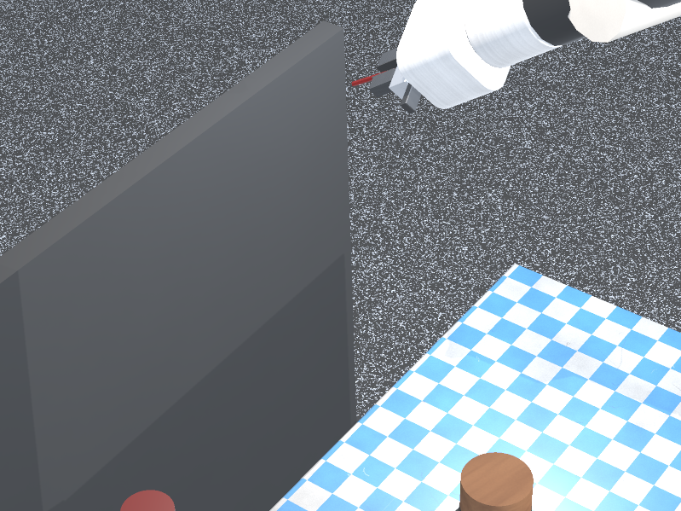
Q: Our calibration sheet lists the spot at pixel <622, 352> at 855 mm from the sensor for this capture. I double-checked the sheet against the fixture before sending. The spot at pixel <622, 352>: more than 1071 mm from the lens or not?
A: No.
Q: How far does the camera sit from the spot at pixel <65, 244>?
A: Depth: 770 mm.
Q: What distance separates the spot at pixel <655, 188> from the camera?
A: 2075 mm from the camera.
